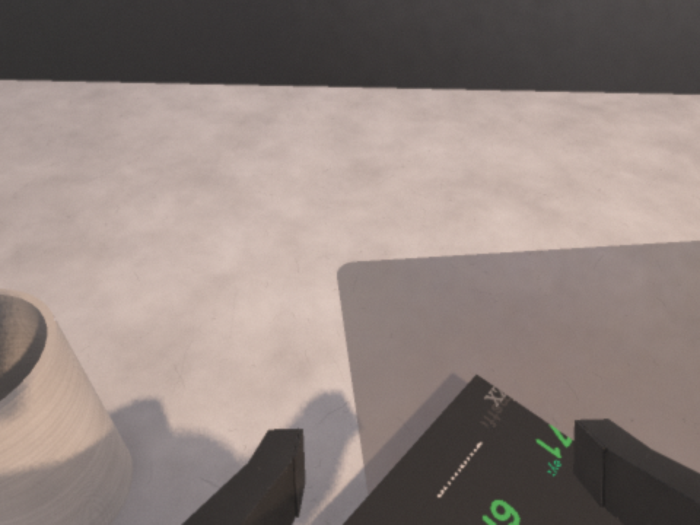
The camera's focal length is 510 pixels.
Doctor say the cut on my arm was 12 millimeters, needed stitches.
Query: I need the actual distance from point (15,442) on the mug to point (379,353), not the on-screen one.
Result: In the real scene, point (15,442) on the mug and point (379,353) are separated by 194 millimeters, point to point.
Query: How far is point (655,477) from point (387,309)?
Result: The distance from point (655,477) to point (387,309) is 230 millimeters.
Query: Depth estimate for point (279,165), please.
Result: In camera coordinates, point (279,165) has a depth of 472 millimeters.
